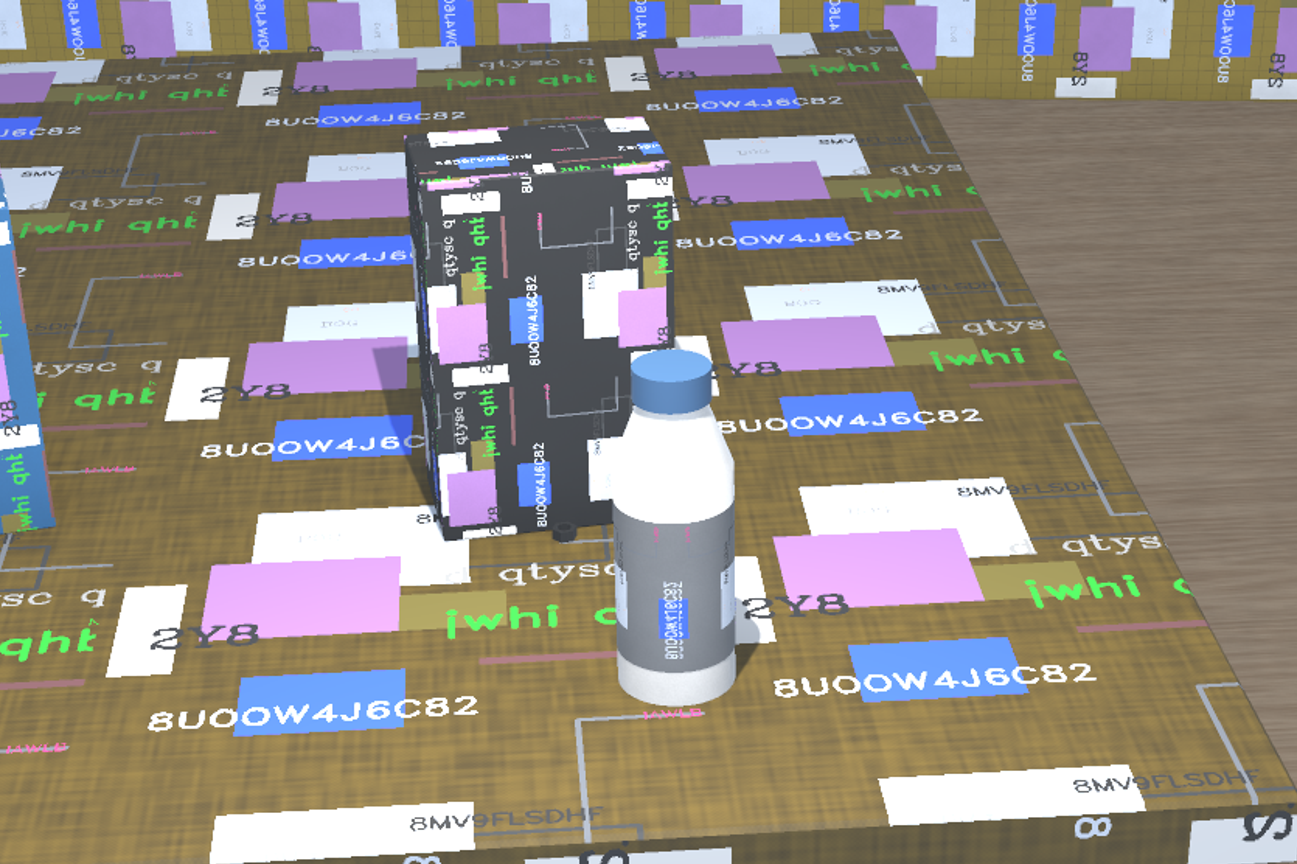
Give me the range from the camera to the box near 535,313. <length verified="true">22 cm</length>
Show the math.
Physical size ≈ 22.0 cm (your figure)
Endpoints: (536, 125), (563, 520)
Apparent size = √((563 − 536)² + (520 − 125)²) = 396 px
Focal length ≈ 2550 px
Distance = focal length × physical size / apparent size = 2550 × 22.0 / 396 = 141.7 cm
